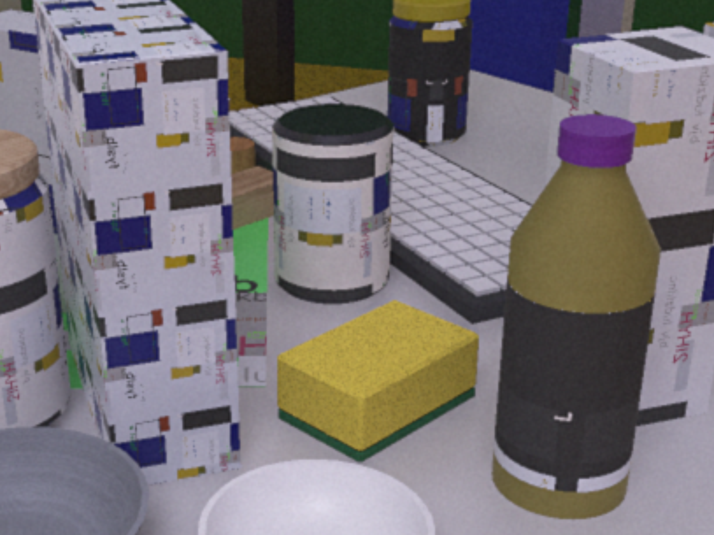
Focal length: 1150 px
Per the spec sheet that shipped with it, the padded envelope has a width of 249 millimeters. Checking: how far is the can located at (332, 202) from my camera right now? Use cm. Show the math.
True span ≈ 7.1 cm
Edges: (274, 203), (390, 203)
Span in pixels = 390 − 274 = 116 px
Distance from the camera = focal length × true span / span in pixels = 1150 × 7.1 / 116 = 70.4 cm
